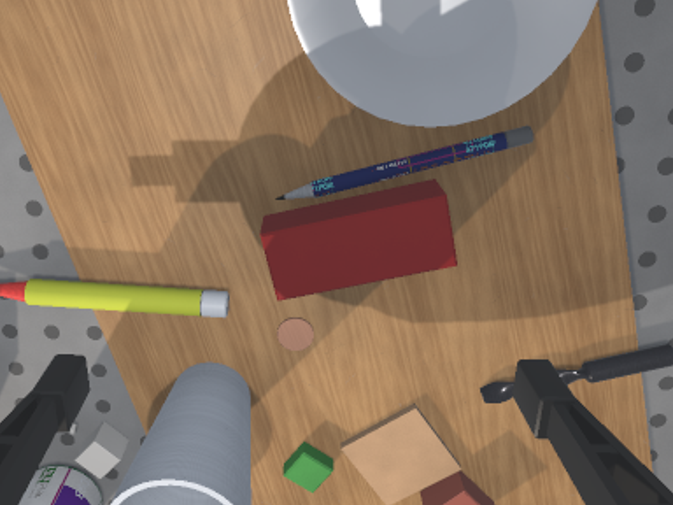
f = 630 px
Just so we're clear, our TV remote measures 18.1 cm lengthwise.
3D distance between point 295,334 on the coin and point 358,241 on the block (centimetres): 8.3
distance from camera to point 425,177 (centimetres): 33.9
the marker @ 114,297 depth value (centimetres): 34.2
